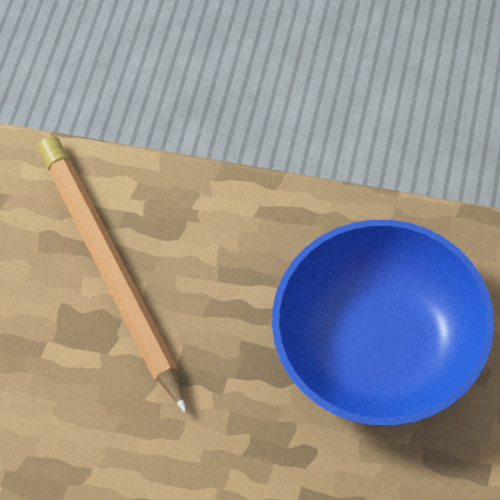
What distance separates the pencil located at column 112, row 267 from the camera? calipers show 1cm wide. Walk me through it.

Real size = 1.0 cm (your figure)
Edges: (104, 280), (126, 268)
Size in pixels = √((126 - 104)² + (280 - 268)²) = 25 px
Focal length ≈ 1150 px
Depth = focal length × real size / size in pixels = 1150 × 1.0 / 25 = 46.0 cm
